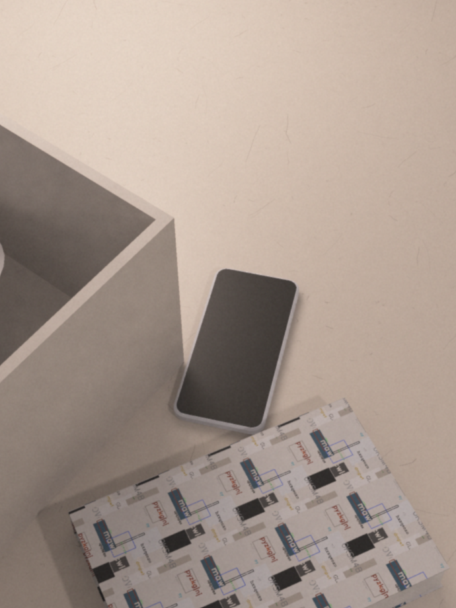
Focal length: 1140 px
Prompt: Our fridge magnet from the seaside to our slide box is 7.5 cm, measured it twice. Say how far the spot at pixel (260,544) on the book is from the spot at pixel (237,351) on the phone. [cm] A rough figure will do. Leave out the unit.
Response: 17

